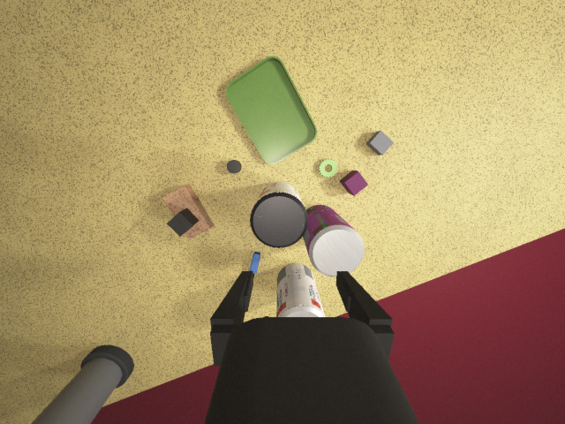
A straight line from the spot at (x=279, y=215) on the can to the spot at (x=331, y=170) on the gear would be 14.7 centimetres long.
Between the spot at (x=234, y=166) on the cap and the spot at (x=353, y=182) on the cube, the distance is 18.4 centimetres.
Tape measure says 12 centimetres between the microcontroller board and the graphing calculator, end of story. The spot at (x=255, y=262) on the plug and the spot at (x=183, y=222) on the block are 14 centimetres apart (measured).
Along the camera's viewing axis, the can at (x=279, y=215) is 24.5 centimetres out.
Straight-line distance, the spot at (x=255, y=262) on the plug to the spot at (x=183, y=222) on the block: 14 centimetres.
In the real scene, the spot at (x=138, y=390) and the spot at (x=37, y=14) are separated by 68.9 centimetres, point to point.
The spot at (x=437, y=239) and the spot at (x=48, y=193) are 68.5 centimetres apart.
